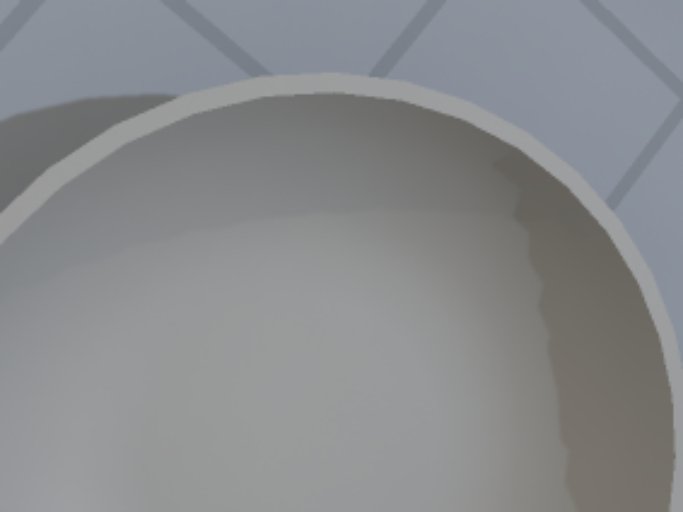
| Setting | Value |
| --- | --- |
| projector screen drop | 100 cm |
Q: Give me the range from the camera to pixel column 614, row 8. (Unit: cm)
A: 21cm
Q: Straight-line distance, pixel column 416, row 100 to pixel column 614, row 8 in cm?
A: 6cm
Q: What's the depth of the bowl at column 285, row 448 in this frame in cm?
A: 19.9cm
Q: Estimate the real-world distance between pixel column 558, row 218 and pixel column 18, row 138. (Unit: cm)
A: 9cm
